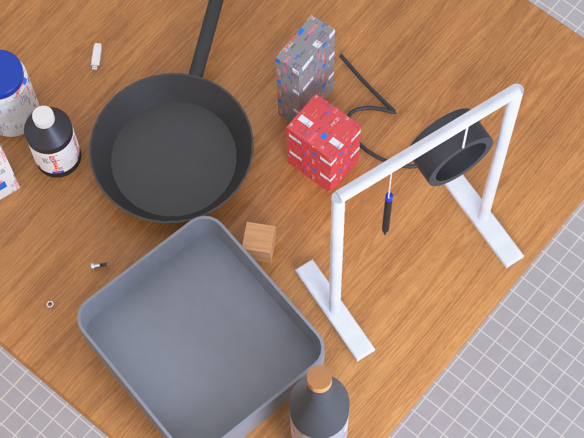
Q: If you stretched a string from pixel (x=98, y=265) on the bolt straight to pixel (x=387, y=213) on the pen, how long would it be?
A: 0.48 m
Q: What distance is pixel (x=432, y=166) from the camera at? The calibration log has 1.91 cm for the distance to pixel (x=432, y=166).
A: 1.91 cm can't be right. It looks like about 1.91 m.
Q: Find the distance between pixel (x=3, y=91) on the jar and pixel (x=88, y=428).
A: 1.04 m
